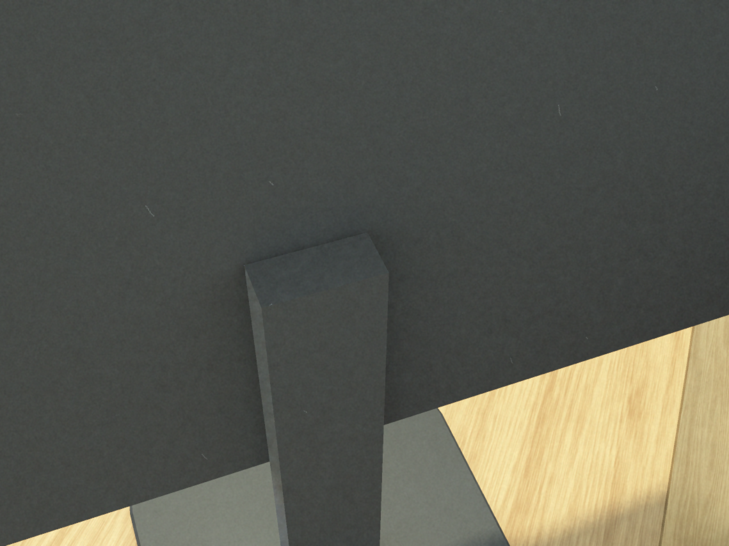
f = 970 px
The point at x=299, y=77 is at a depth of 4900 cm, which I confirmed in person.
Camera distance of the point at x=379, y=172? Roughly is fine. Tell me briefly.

40 cm from the camera.

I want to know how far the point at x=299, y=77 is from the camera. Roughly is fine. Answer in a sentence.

Roughly 35 cm. The 4900 cm figure must have the wrong number or unit.

